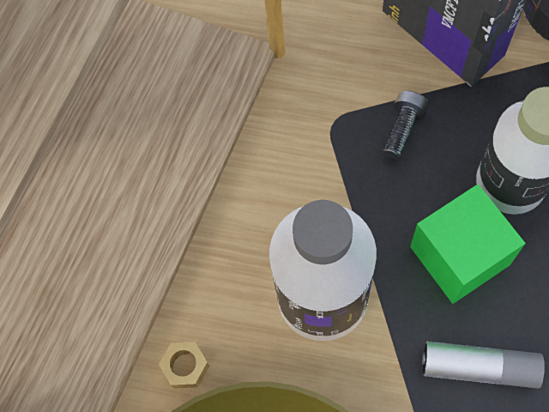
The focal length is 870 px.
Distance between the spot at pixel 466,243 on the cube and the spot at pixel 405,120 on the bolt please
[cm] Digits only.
10.5
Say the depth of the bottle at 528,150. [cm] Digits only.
49.3
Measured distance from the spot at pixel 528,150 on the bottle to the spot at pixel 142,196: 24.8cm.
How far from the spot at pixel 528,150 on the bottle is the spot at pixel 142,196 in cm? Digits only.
24.8
